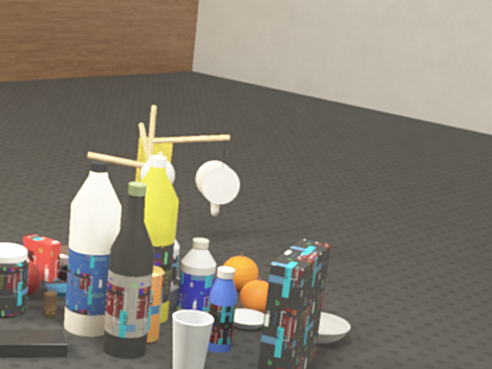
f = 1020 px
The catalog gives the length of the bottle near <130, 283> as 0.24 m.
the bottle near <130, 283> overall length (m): 0.24
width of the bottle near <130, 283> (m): 0.06
